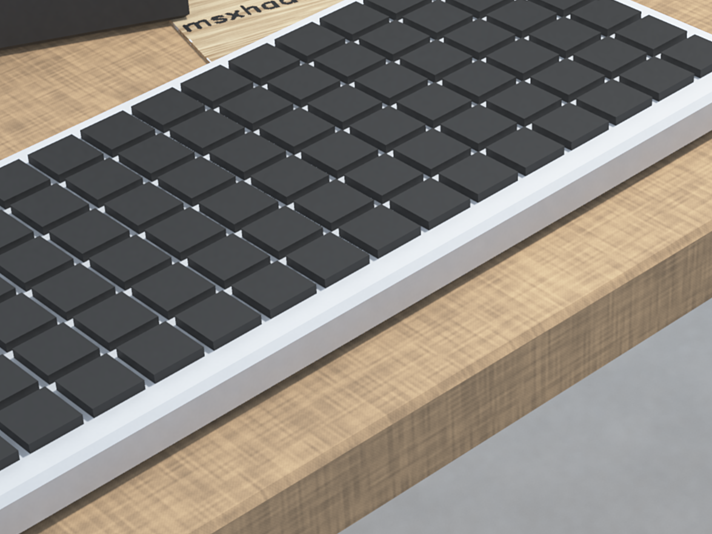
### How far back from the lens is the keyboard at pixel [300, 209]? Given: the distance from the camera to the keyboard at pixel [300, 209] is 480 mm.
480 mm

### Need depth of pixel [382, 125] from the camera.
507 mm

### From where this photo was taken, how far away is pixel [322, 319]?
448 mm

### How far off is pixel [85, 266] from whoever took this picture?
463 mm

